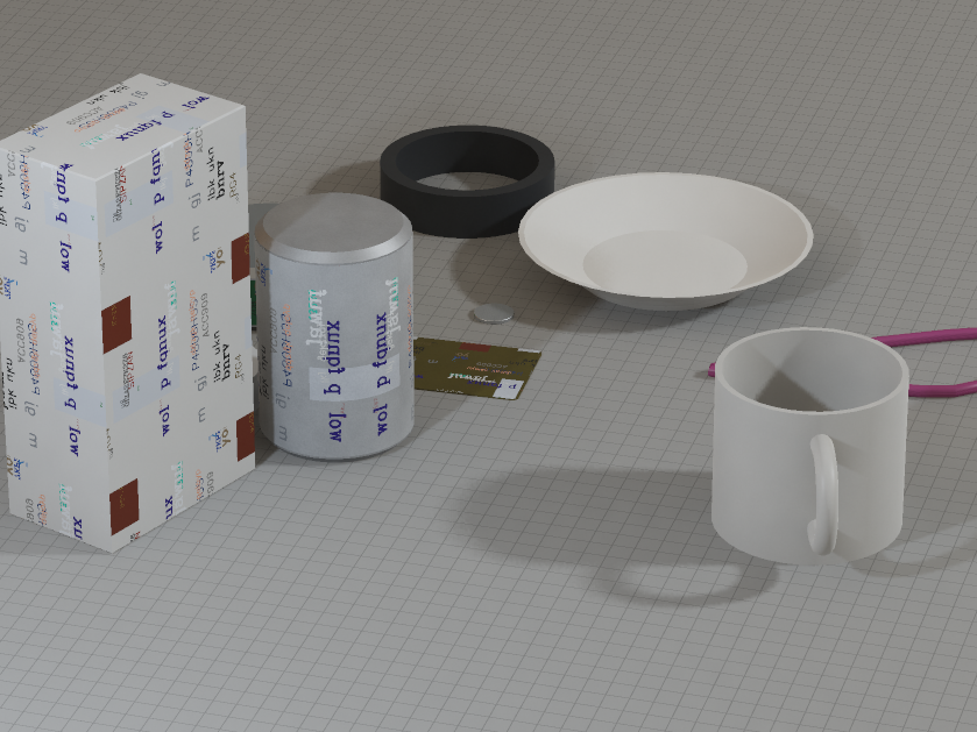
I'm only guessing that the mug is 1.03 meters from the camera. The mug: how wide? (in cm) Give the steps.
Distance from the camera ~ 201.9 cm
Edge pixels: (714, 443), (904, 449)
Size in the image = sqrt((904 - 714)**2 + (449 - 443)**2) = 190 px
Focal length ~ 4460 px
True size = distance from the camera * size in the image / focal length = 201.9 * 190 / 4460 = 8.6 cm
